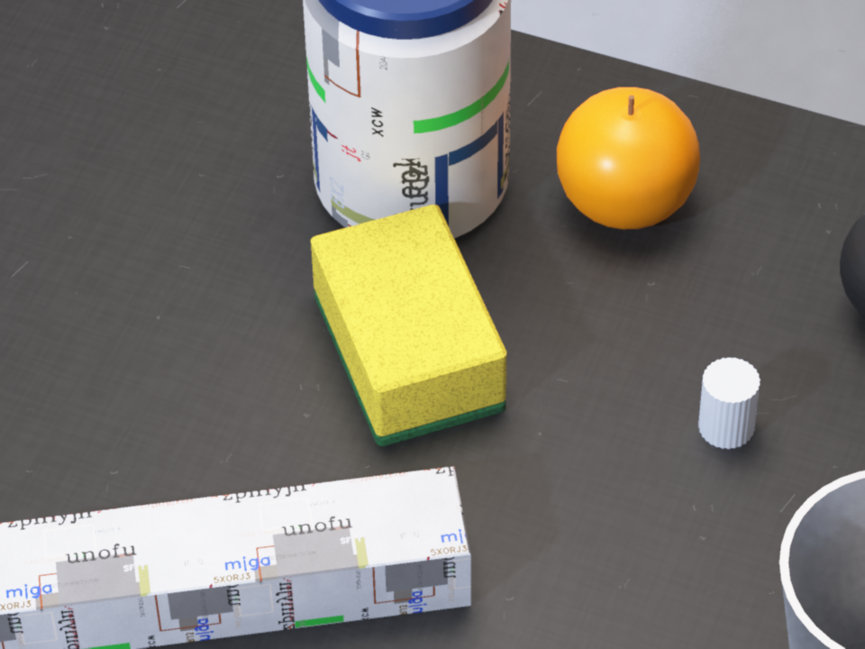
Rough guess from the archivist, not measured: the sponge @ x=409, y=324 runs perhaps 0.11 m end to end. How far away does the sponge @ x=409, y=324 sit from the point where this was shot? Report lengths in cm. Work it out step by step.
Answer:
Actual size ≈ 9.5 cm
Edge pixels: (367, 222), (453, 425)
Apparent size = √((453 - 367)² + (425 - 222)²) = 220 px
Focal length ≈ 3110 px
Depth = focal length · actual size / apparent size = 3110 · 9.5 / 220 = 134.3 cm
